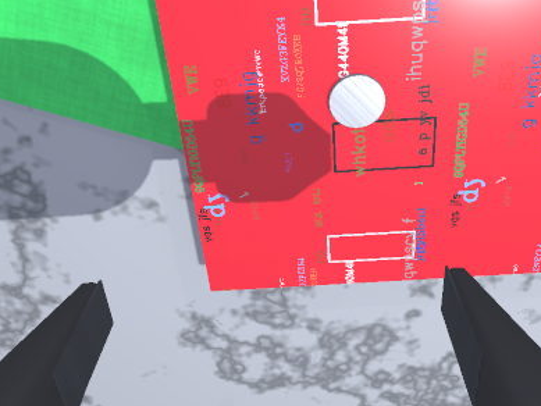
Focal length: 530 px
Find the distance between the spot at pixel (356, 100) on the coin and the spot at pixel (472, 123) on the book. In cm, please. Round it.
4
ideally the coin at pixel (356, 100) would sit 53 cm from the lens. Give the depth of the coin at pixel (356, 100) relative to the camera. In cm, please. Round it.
17
